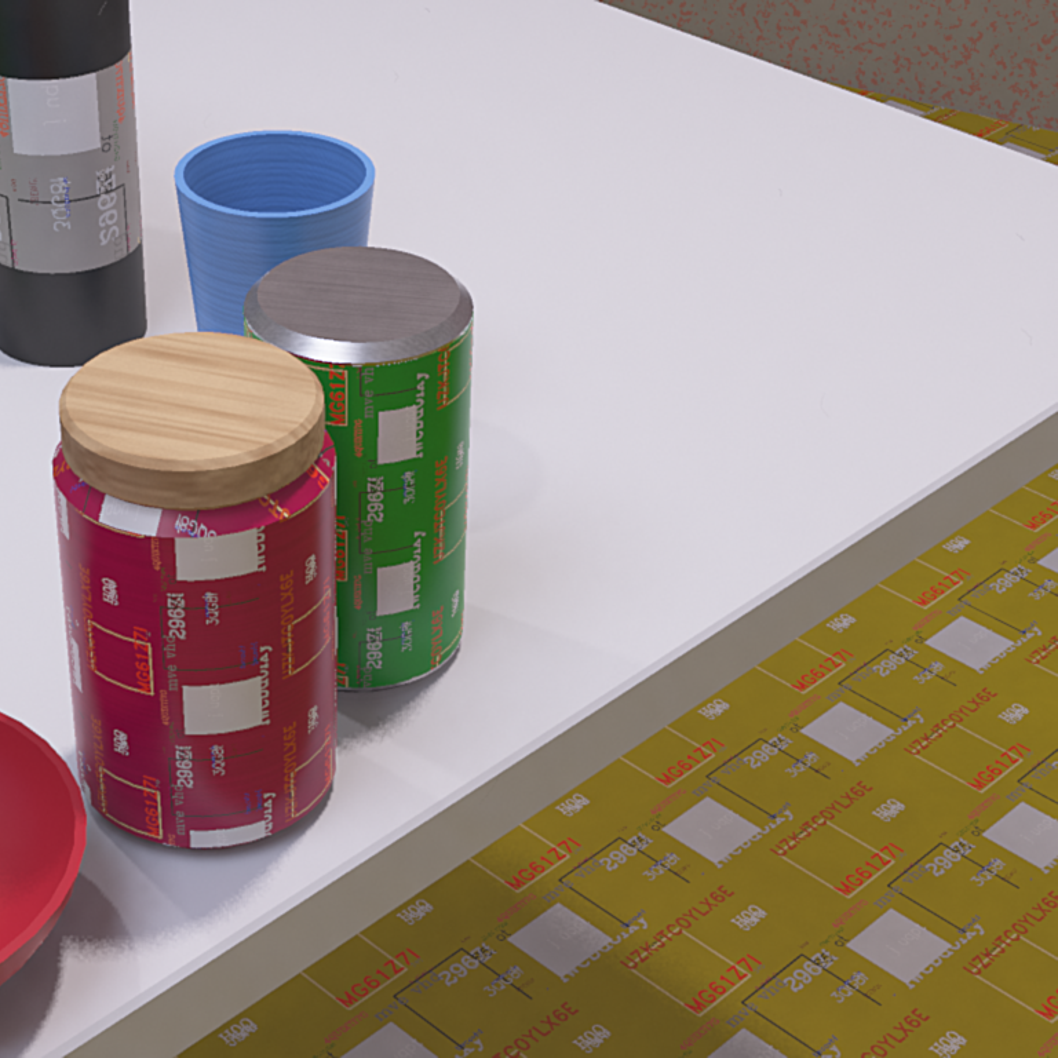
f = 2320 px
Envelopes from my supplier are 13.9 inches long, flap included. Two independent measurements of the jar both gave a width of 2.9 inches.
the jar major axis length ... 5.7 inches.
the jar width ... 2.9 inches.
